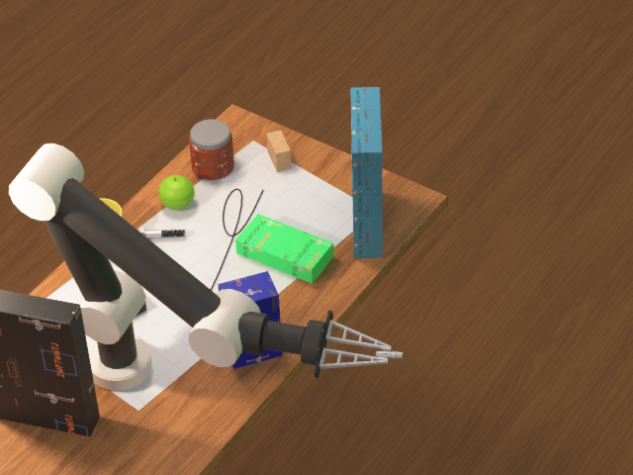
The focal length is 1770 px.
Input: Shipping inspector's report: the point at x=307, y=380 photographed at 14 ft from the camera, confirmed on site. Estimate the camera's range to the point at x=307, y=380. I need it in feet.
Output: 14
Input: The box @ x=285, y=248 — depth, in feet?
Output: 11.1
